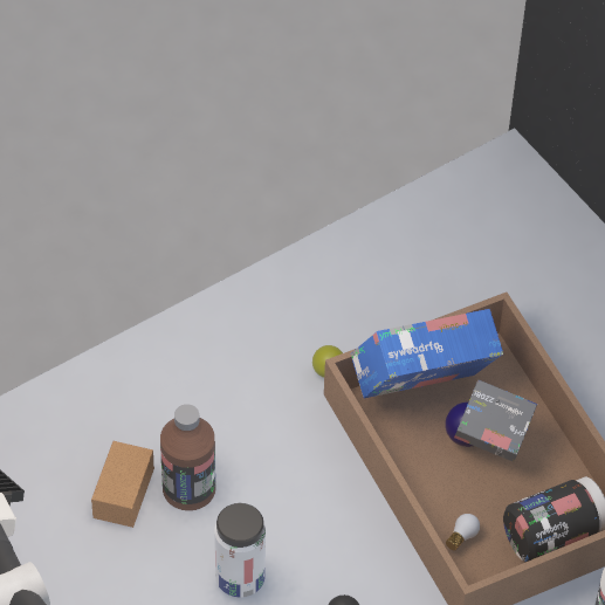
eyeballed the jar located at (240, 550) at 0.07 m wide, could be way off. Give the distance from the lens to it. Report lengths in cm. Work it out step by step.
True span ≈ 5.8 cm
Edge pixels: (215, 550), (265, 550)
Apparent span = 265 - 215 = 50 px
Focal length ≈ 2520 px
Depth = focal length · true span / apparent span = 2520 · 5.8 / 50 = 292.3 cm
